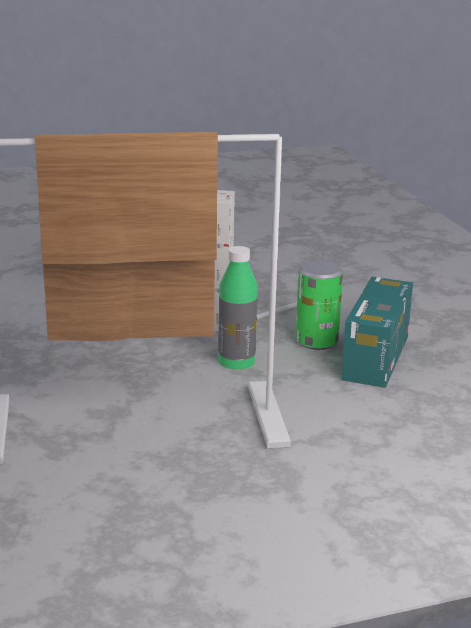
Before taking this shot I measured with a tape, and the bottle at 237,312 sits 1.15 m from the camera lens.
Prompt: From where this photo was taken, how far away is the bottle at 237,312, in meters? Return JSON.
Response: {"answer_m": 1.15}

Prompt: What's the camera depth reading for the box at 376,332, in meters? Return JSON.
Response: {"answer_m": 1.12}

